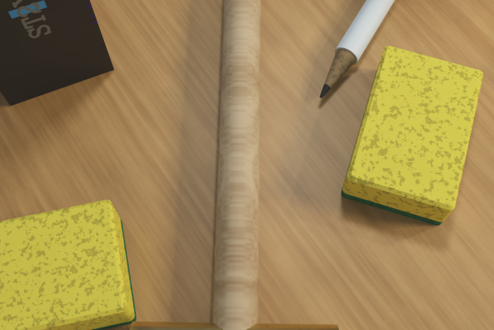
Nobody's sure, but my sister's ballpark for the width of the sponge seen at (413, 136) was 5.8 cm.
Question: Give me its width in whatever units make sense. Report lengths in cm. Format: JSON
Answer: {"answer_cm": 6.2}

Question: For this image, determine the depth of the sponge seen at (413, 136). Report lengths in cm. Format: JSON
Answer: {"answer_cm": 38}

